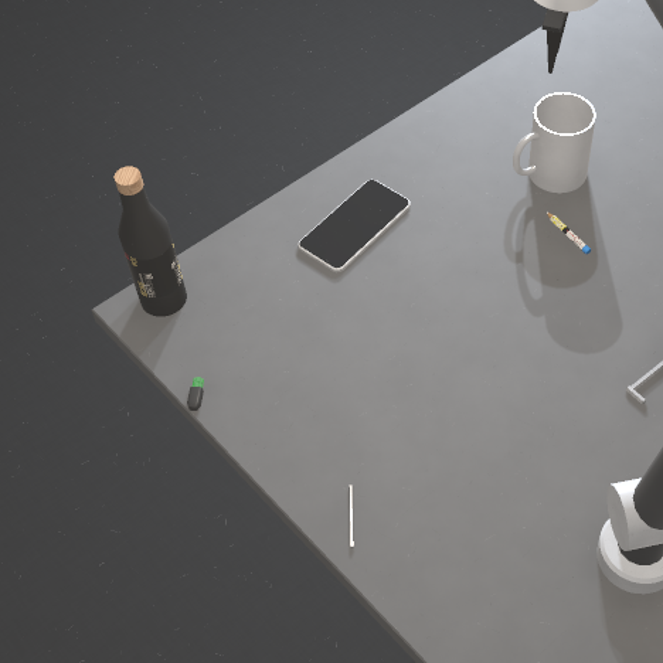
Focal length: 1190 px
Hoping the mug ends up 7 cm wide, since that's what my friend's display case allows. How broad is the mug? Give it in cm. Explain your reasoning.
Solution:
Distance ≈ 161.8 cm
Edge pixels: (524, 137), (590, 147)
Span in pixels = √((590 - 524)² + (147 - 137)²) = 67 px
Real span = distance · span in pixels / focal length = 161.8 · 67 / 1190 = 9.1 cm
